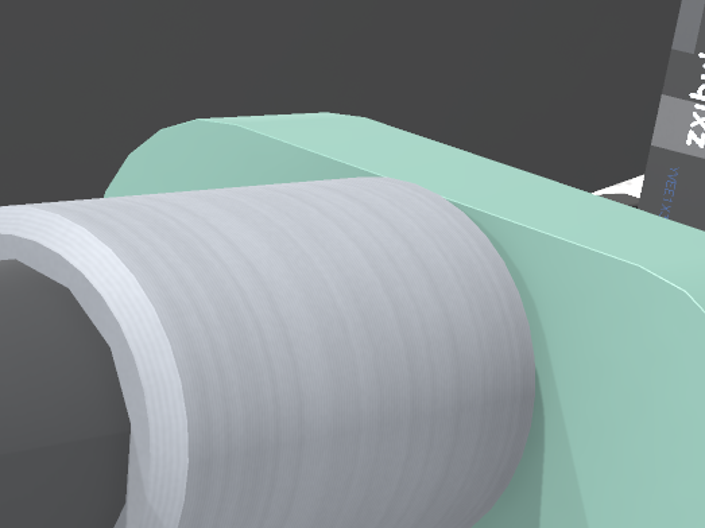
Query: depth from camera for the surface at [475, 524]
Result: About 36.3 cm.
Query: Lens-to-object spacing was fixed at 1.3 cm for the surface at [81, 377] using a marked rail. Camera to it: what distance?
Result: I think there's been a mix-up: it looks like 29.6 cm, not 1.3 cm.
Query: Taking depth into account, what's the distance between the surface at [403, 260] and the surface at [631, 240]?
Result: About 3.6 cm.
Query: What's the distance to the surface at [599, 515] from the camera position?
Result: About 35 cm.
